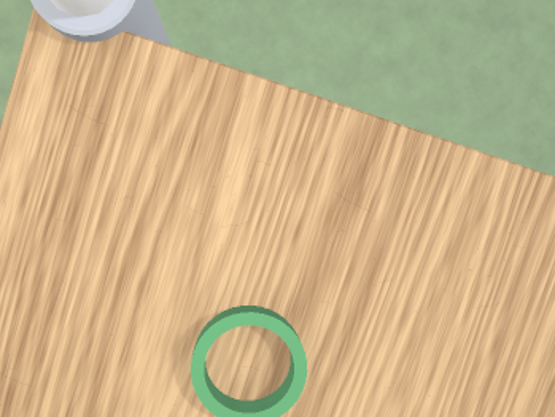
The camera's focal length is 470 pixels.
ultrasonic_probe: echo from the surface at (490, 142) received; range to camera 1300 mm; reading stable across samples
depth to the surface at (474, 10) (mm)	1282
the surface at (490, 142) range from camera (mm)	1300
